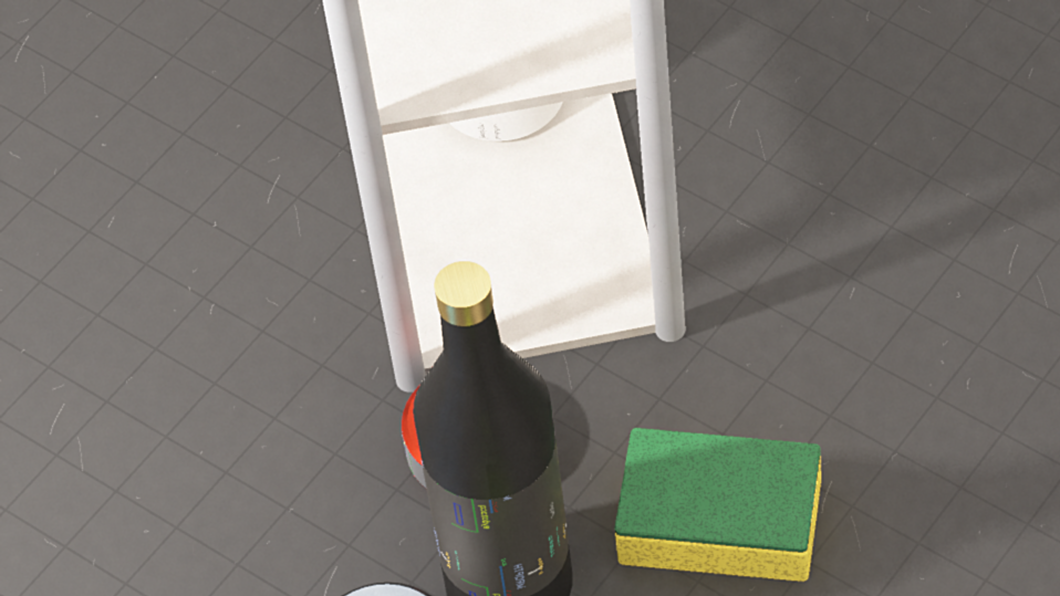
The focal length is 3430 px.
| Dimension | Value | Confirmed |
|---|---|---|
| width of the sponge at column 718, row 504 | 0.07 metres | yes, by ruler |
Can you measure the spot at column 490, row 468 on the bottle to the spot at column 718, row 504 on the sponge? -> 0.17 metres
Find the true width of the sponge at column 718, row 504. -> 0.07 metres
